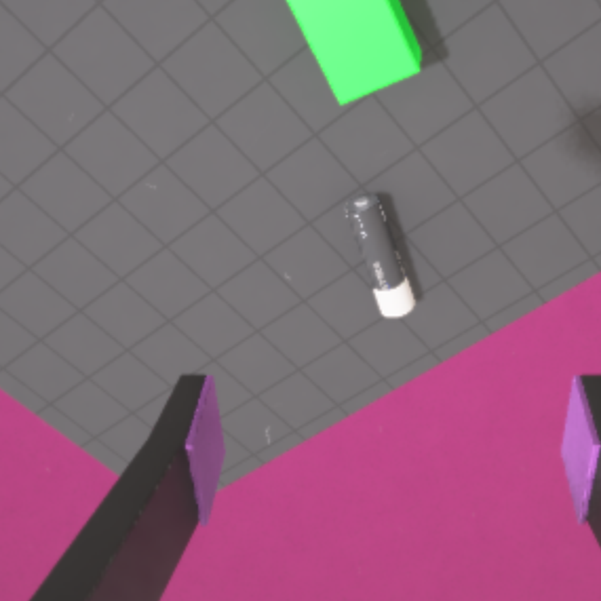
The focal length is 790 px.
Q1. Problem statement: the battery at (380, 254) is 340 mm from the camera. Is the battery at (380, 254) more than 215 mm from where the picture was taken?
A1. Yep

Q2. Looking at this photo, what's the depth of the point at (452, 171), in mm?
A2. The depth is 330 mm.

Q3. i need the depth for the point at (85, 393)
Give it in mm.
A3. That's 432 mm.

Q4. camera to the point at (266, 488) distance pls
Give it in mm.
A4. The depth is 1660 mm.

